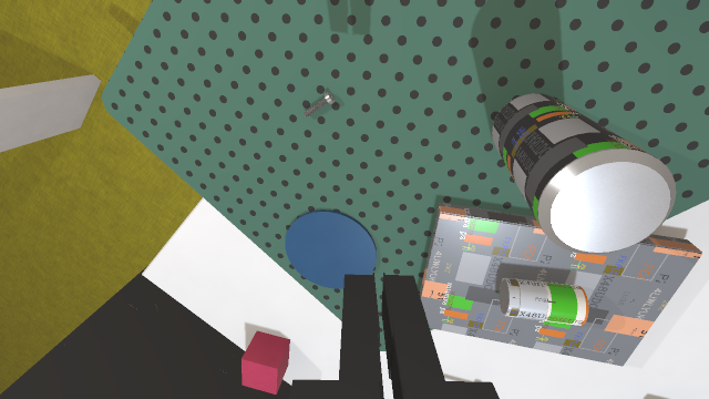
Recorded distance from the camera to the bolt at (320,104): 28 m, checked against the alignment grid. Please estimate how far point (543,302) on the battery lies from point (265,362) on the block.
31.4 centimetres
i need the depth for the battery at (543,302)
27.7 centimetres
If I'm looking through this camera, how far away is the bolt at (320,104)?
About 27.8 centimetres, going by the photo. Is 28 m a typo?
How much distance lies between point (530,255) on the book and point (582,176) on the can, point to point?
17.2 centimetres
